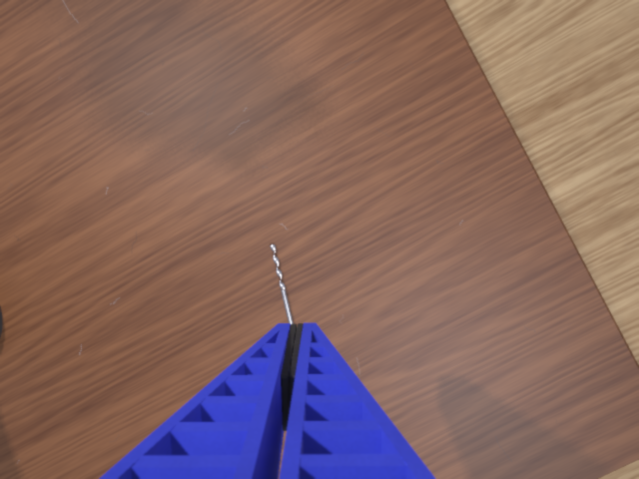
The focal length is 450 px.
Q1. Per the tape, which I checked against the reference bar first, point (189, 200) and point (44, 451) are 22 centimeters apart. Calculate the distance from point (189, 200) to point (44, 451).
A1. 22 centimeters

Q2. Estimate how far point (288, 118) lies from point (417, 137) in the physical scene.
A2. 8.8 centimeters

